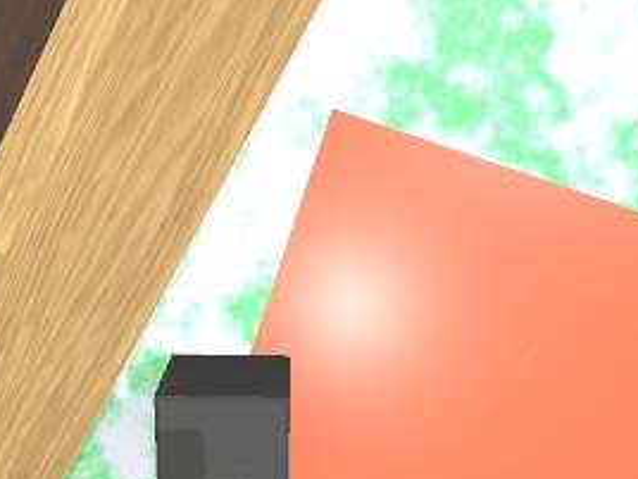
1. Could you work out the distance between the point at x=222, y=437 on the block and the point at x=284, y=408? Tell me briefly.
Roughly 0.7 in in a straight line.
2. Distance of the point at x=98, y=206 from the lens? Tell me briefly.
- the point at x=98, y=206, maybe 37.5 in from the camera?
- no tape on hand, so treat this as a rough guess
The point at x=98, y=206 sits about 37.6 in away.
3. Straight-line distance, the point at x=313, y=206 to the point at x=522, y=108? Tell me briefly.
Approximately 2.5 in.
